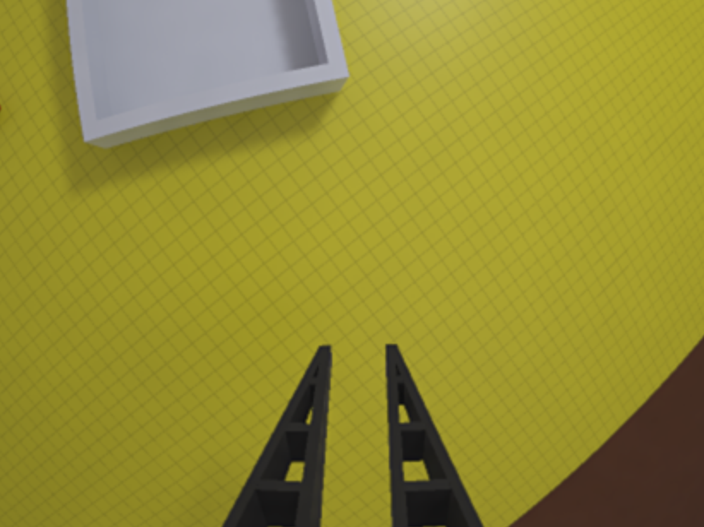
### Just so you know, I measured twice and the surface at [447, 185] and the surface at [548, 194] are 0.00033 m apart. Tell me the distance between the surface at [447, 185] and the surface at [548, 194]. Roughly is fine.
It looks closer to 0.06 m, so I'd double-check that 0.00033 m.

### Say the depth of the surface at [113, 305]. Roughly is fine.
About 0.23 m.

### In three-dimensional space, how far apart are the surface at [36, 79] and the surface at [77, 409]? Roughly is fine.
About 0.17 m.

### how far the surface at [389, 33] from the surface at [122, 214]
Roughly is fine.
About 0.16 m.

